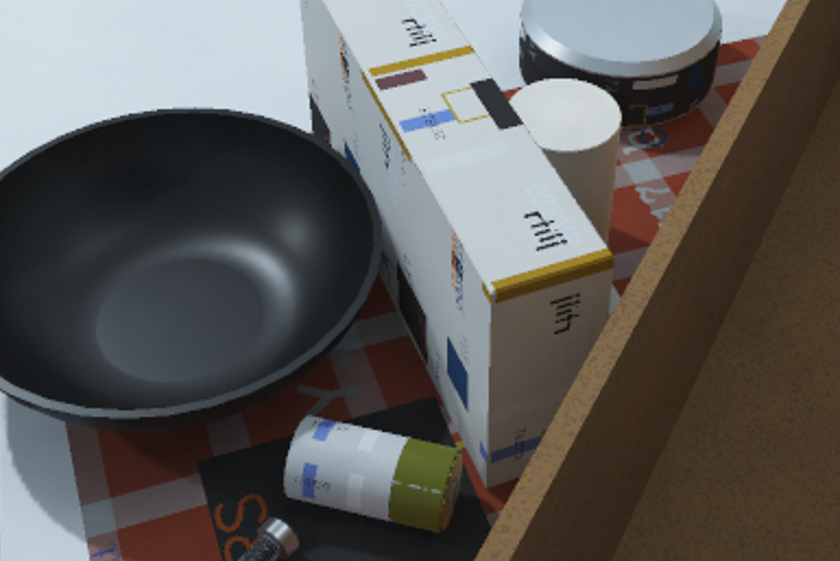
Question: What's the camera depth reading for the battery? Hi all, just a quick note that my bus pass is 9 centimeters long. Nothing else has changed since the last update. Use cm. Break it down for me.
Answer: Actual span ≈ 5.2 cm
Opposite edges: (288, 453), (456, 492)
Apparent span = √((456 − 288)² + (492 − 453)²) = 172 px
Focal length ≈ 1330 px
Depth = focal length × actual span ÷ apparent span = 1330 × 5.2 ÷ 172 = 40.2 cm
